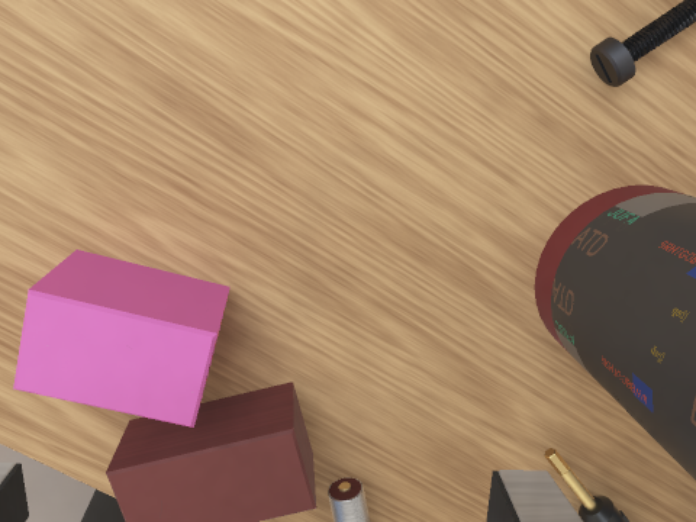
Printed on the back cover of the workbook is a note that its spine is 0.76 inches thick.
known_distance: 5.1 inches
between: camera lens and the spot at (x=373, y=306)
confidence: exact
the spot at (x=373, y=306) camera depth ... 5.1 inches
